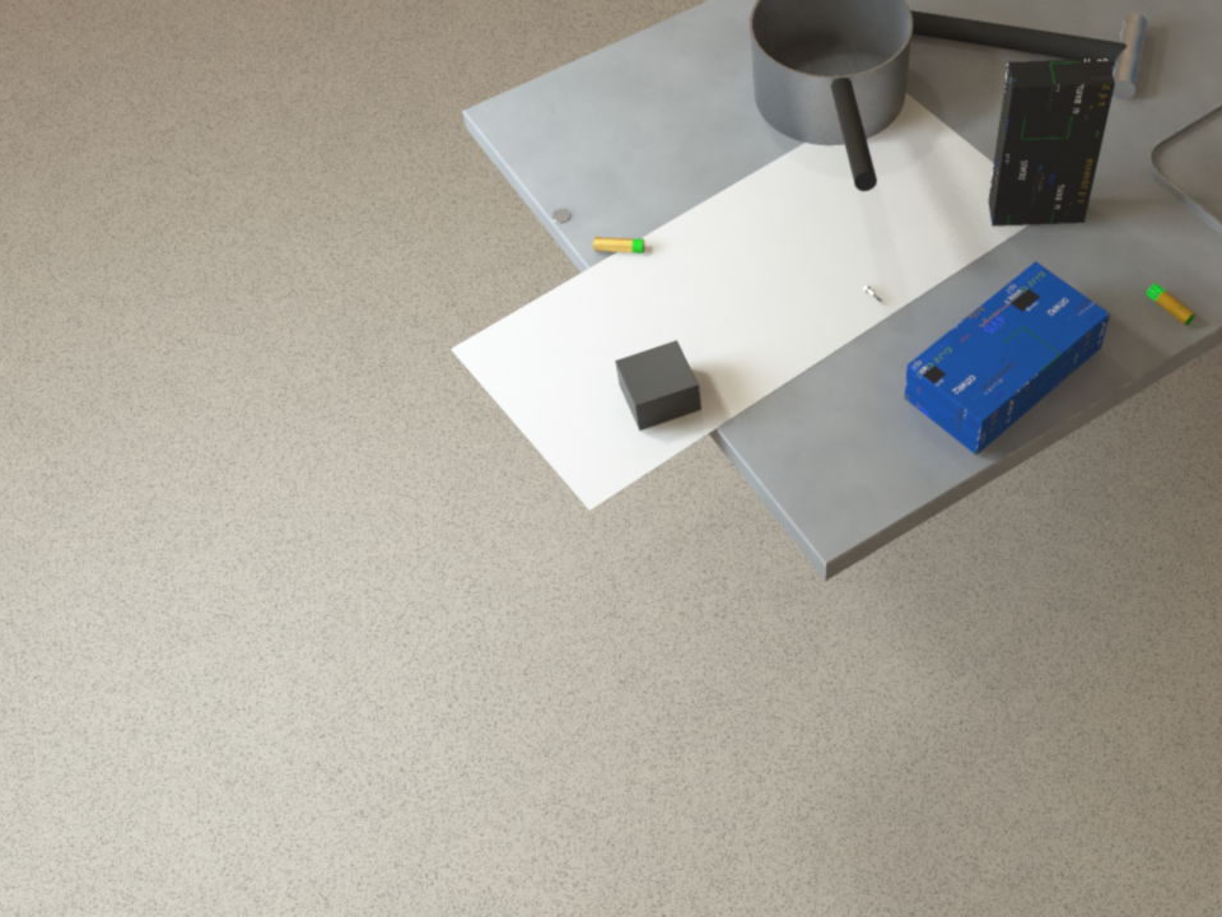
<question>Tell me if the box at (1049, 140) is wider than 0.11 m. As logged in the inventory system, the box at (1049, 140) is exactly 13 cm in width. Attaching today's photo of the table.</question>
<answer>yes</answer>
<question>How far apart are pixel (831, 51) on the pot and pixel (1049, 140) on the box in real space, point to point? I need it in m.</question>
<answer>0.45</answer>
